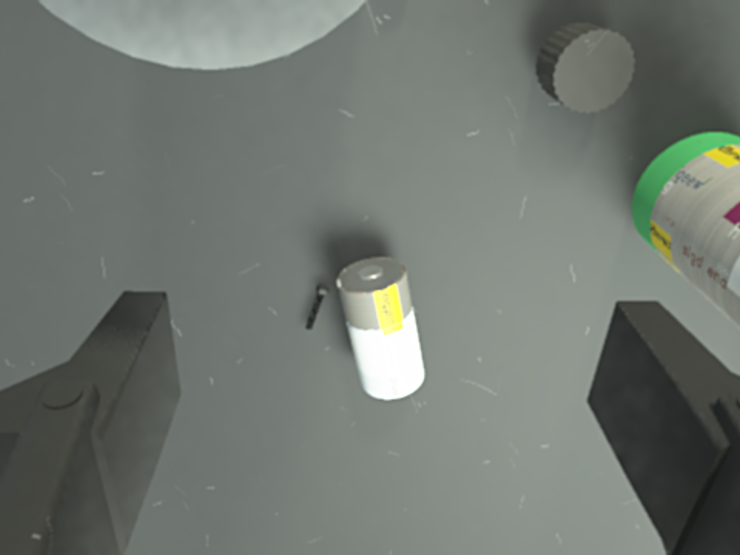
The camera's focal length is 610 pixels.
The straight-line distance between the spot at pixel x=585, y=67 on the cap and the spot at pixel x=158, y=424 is 16.5 centimetres.
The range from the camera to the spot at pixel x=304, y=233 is 23.2 centimetres.
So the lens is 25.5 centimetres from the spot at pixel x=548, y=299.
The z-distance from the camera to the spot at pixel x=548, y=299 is 25.5 centimetres.
